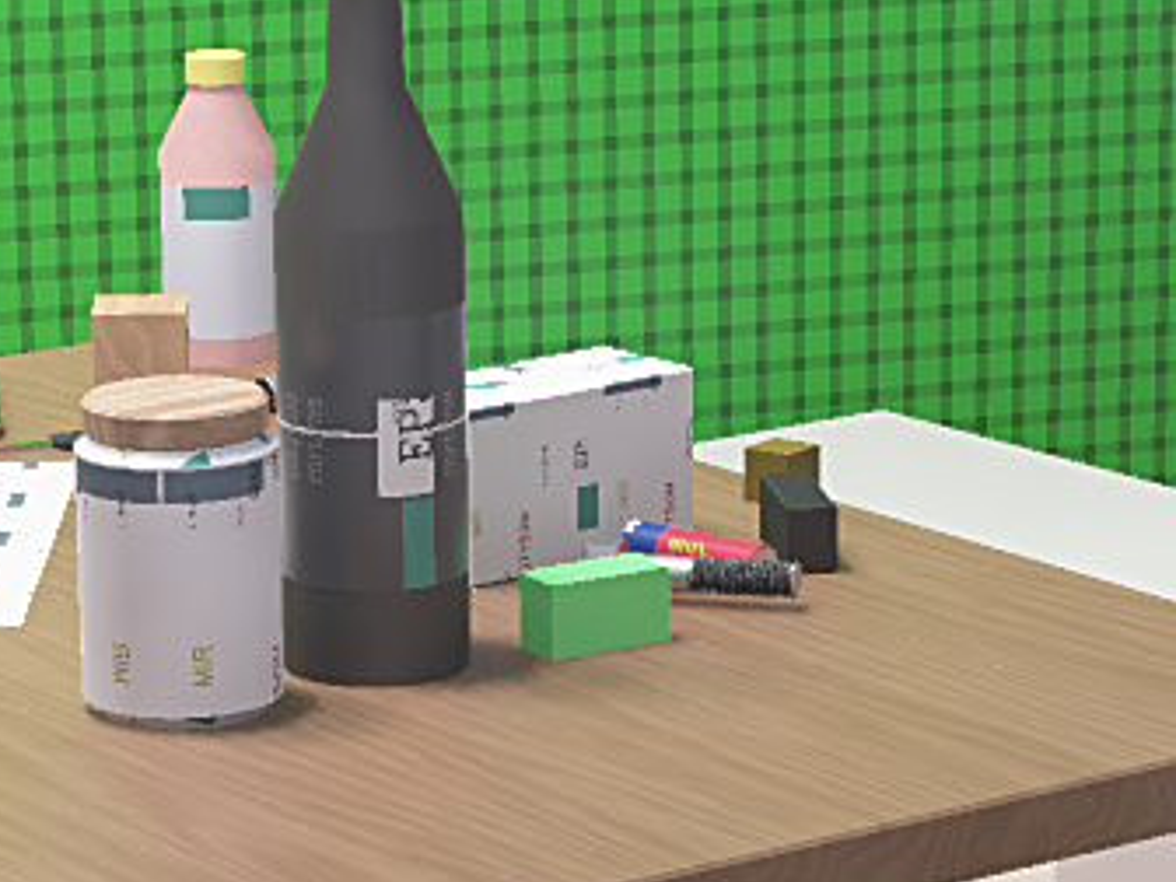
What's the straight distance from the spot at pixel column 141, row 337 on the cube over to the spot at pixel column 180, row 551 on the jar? 0.59 m
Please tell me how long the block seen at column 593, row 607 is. 0.06 m
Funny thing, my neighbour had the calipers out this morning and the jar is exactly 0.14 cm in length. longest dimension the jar That 0.14 cm doesn't fit this picture. I'd estimate 0.14 m.
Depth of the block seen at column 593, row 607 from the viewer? 2.18 m
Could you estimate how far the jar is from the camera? 2.07 m
